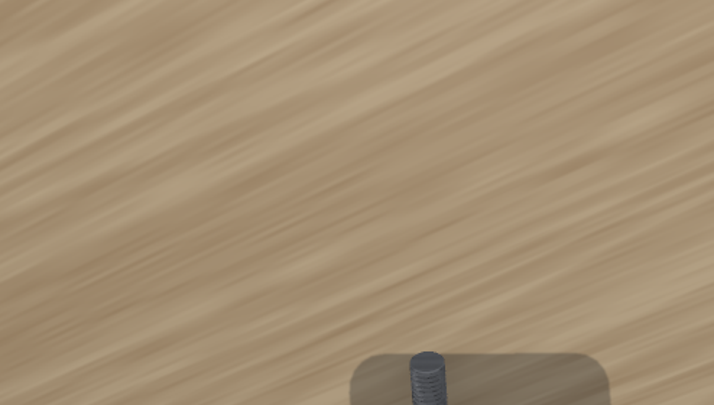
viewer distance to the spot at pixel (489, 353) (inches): 4.7
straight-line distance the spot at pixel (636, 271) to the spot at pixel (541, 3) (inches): 1.8
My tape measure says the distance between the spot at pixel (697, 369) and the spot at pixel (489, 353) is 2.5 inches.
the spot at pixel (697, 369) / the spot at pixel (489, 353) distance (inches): 2.5
